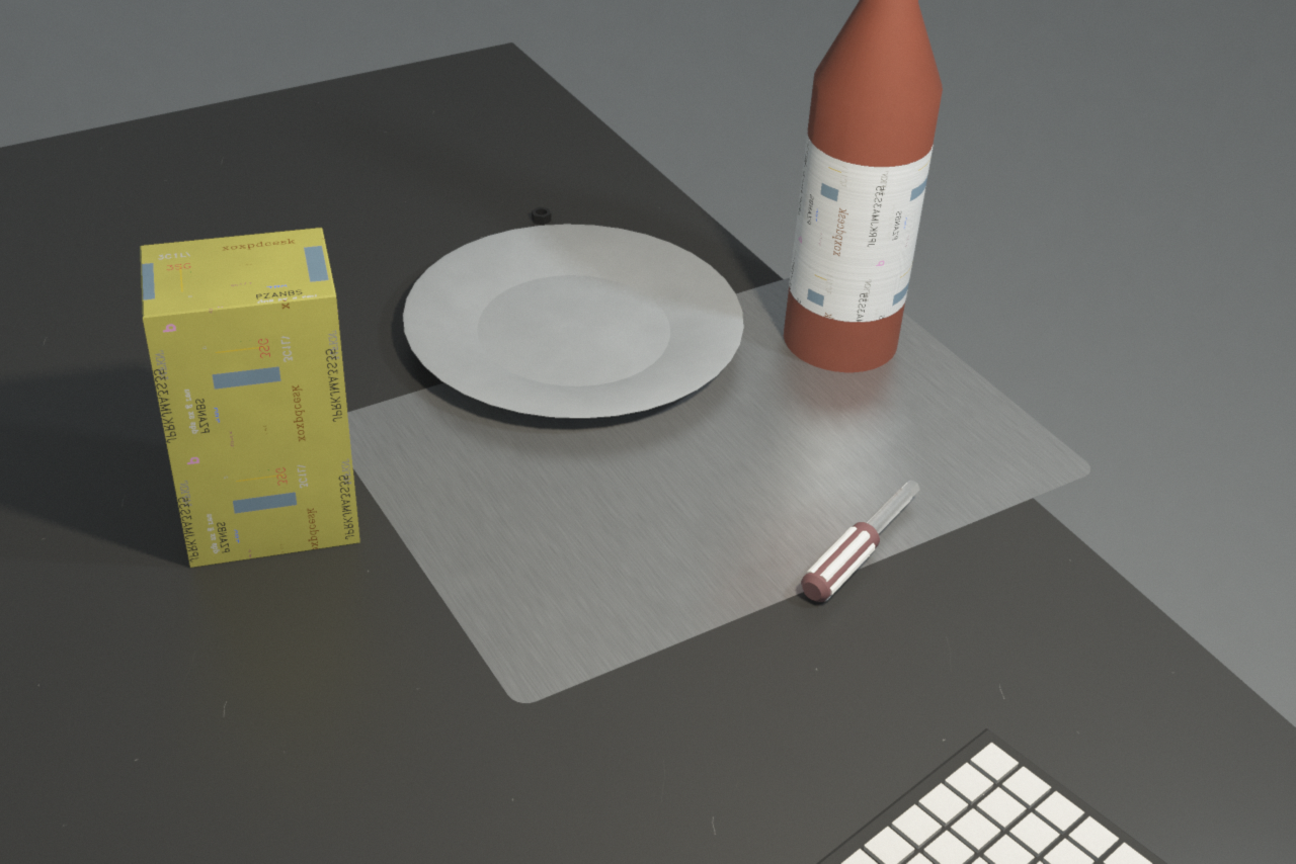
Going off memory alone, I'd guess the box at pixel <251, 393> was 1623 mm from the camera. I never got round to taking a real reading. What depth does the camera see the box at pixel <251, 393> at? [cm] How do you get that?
Physical size ≈ 17.5 cm
Endpoints: (232, 237), (264, 555)
Apparent size = √((264 - 232)² + (555 - 237)²) = 320 px
Focal length ≈ 1570 px
Distance = focal length × physical size / apparent size = 1570 × 17.5 / 320 = 85.9 cm
